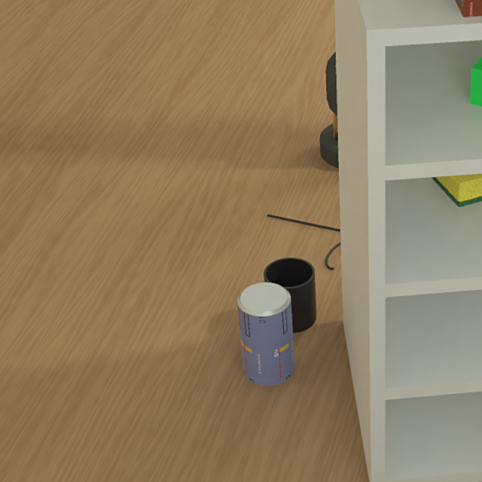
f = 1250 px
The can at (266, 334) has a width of 0.07 m.
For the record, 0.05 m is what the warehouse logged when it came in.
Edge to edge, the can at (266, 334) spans 0.05 m.
